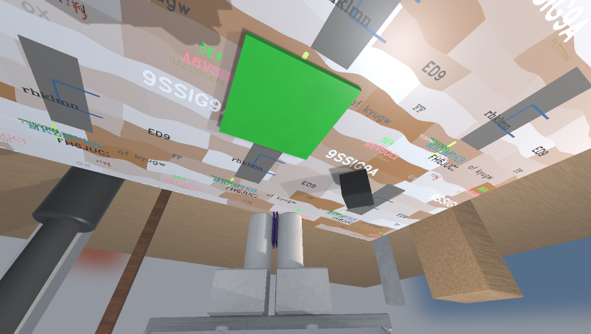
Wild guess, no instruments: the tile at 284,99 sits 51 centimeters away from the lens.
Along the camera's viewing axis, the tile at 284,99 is 20.5 centimeters out.
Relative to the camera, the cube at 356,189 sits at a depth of 28 centimeters.
